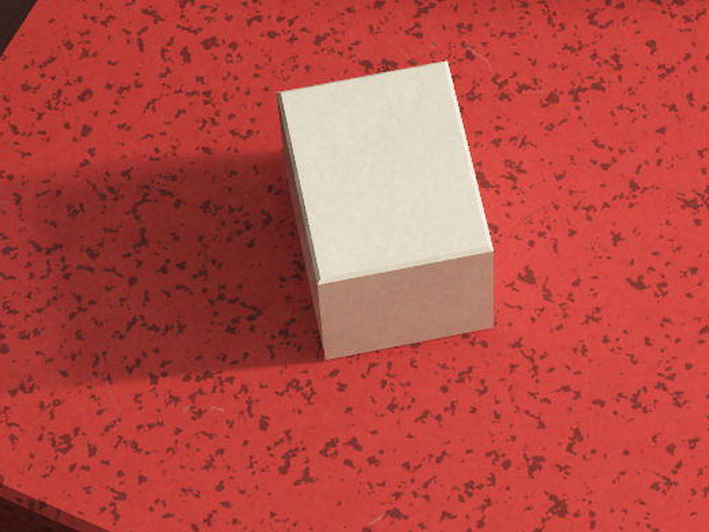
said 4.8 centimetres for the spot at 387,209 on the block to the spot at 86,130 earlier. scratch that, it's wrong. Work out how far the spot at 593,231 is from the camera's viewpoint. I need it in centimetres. 68.9 centimetres
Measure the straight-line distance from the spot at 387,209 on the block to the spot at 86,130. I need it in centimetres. 8.6 centimetres
